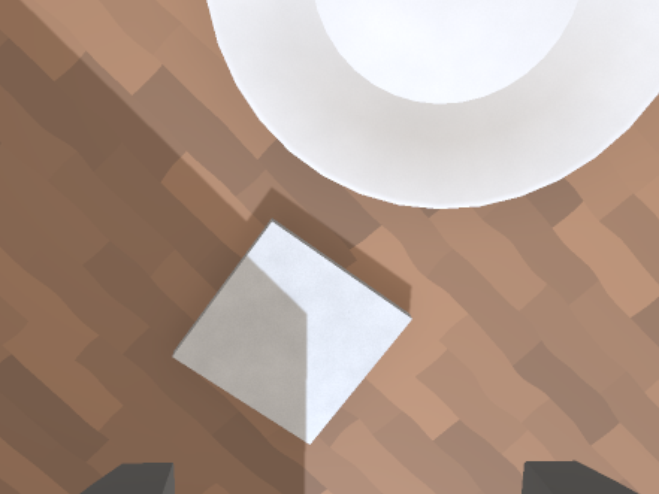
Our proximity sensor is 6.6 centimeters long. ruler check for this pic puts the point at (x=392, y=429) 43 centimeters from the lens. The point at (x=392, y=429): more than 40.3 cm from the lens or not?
Yes.
